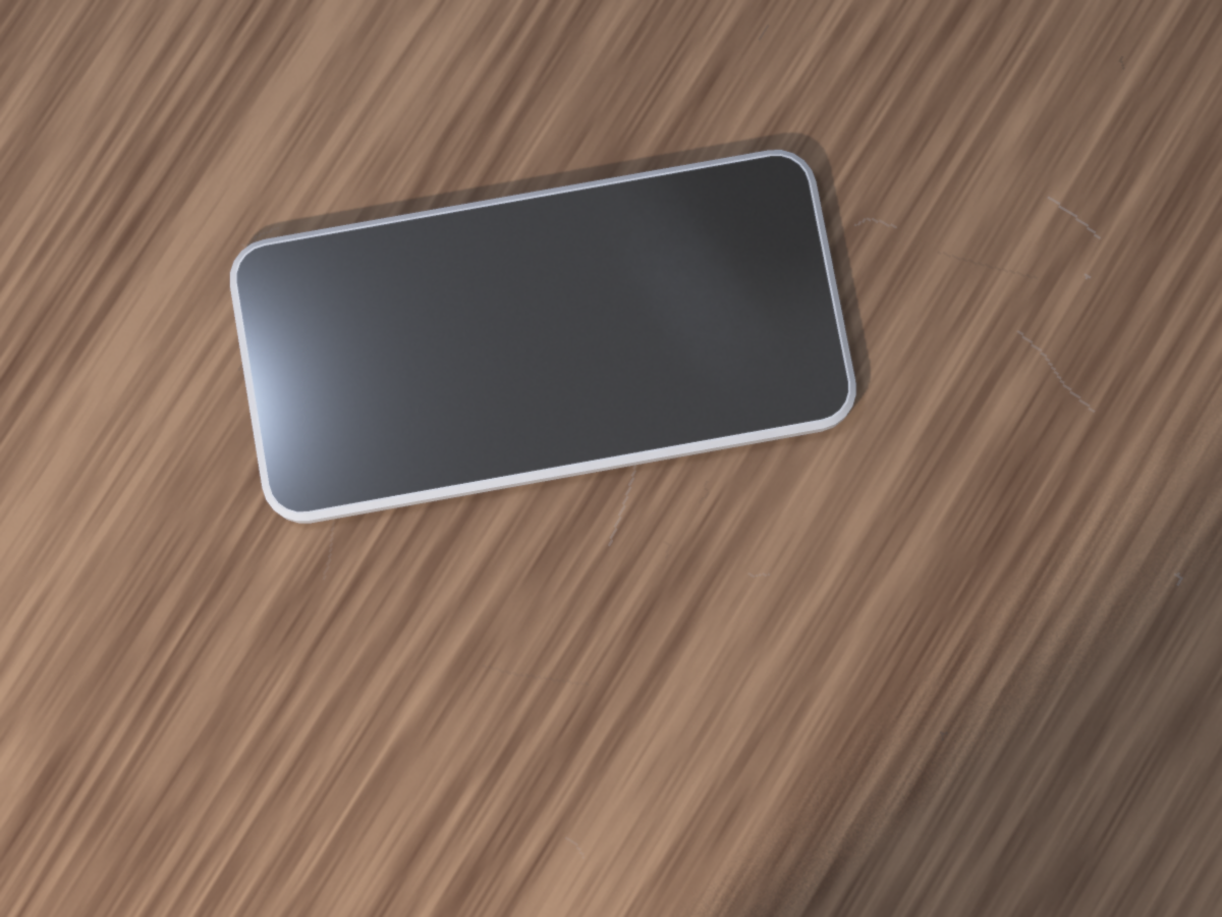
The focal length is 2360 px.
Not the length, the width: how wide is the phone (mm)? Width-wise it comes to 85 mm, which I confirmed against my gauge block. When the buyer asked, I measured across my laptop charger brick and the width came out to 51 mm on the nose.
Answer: 85
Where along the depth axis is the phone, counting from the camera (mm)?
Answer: 690
